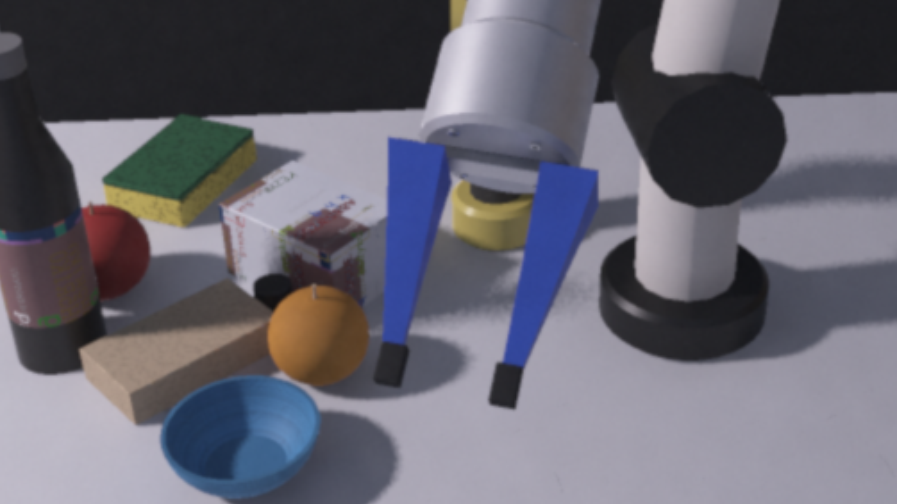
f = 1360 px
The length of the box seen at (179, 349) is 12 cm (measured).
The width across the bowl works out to 9 cm.
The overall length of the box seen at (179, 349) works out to 12 cm.
